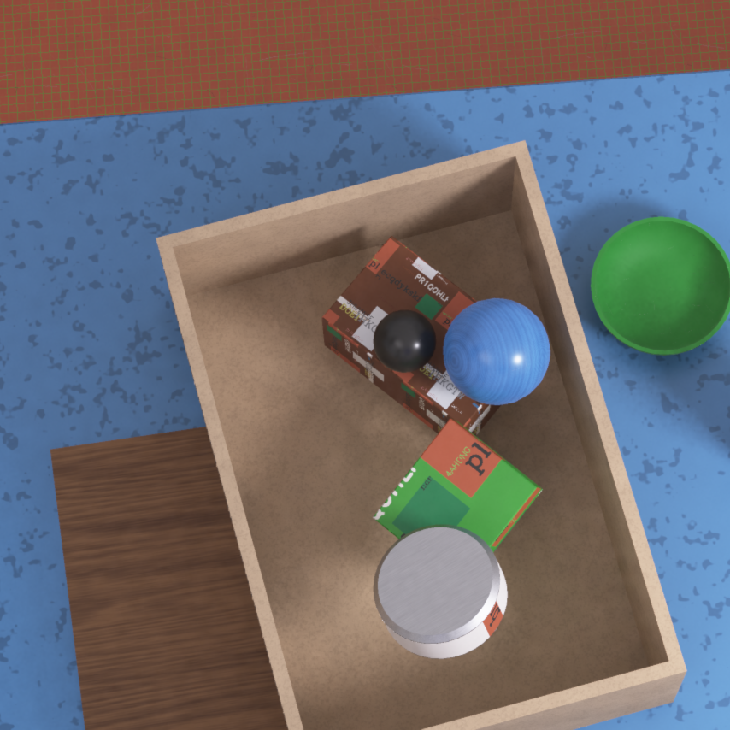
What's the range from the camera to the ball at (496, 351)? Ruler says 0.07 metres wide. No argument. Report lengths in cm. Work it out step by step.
True size ≈ 7.0 cm (your figure)
Edges: (459, 389), (534, 314)
Apparent size = √((534 − 459)² + (389 − 314)²) = 106 px
Focal length ≈ 3240 px
Depth = focal length × true size / apparent size = 3240 × 7.0 / 106 = 214.0 cm
